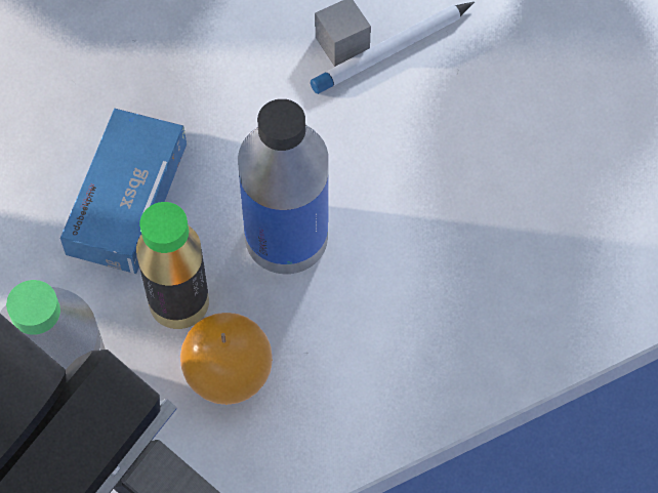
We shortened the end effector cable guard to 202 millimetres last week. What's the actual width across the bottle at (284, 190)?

Close to 57 millimetres.

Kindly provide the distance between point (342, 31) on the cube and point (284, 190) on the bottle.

roughly 204 millimetres

